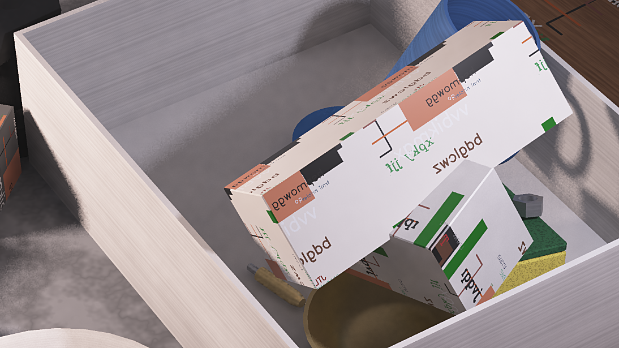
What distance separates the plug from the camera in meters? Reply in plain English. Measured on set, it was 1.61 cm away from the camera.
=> I think there's been a mix-up: it looks like 1.61 m, not 1.61 cm.
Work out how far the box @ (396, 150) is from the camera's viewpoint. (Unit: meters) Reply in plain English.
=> It's about 1.46 m away.
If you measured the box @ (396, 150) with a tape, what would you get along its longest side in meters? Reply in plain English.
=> It measures roughly 0.22 m.
